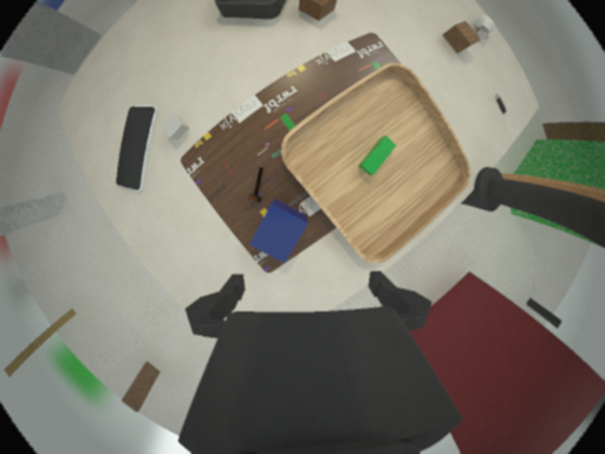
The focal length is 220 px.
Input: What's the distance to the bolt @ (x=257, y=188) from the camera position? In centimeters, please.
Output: 30.2
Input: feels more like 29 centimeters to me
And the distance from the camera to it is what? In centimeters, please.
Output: 30.2
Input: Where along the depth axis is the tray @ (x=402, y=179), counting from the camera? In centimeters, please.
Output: 31.5
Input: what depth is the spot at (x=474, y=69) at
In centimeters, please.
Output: 26
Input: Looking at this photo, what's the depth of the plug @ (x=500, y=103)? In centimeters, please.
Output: 27
